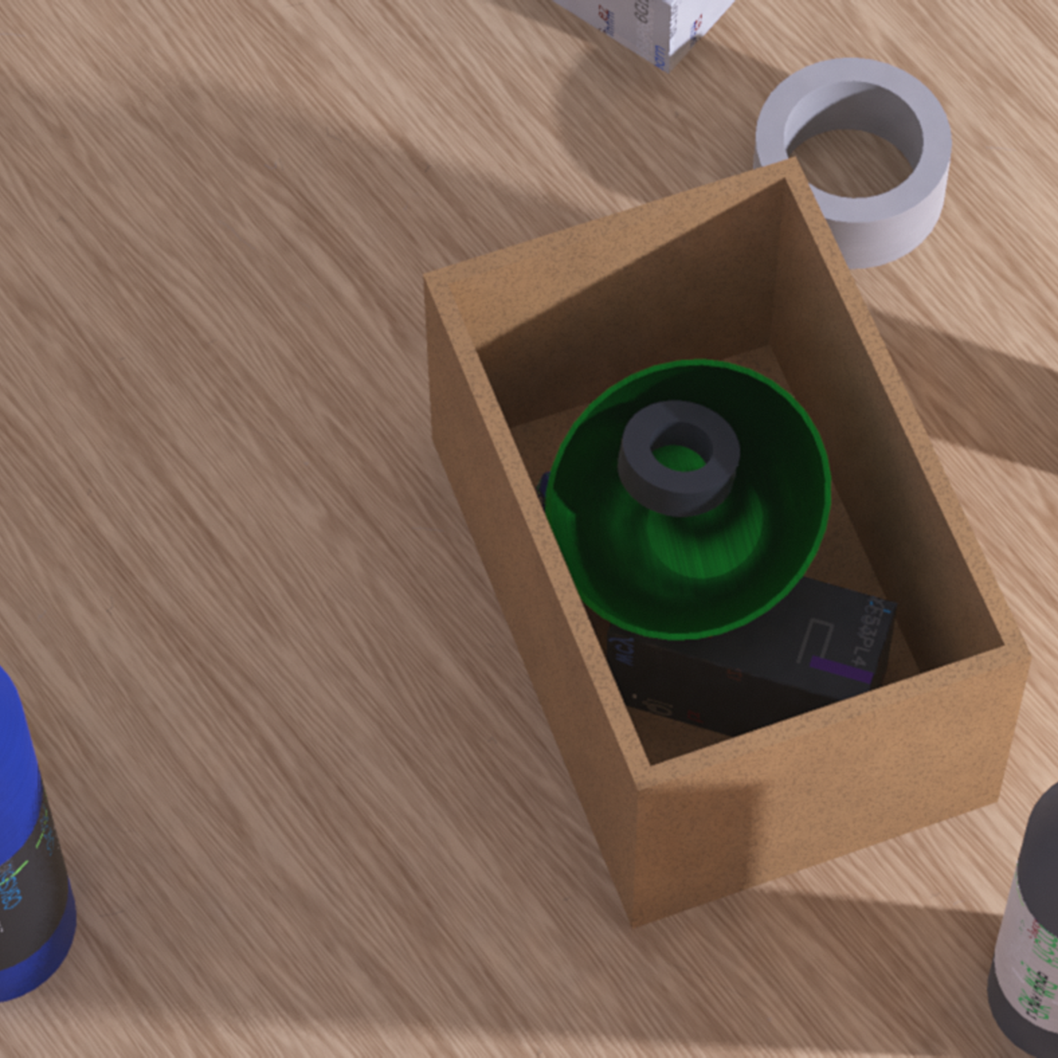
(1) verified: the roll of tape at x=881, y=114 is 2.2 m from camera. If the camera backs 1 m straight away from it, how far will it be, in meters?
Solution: 3.2 m.
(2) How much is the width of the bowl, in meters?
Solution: 0.14 m.
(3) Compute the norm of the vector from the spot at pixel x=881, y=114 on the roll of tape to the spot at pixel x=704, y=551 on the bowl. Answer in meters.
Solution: 0.32 m.
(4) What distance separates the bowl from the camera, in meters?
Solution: 2 m.
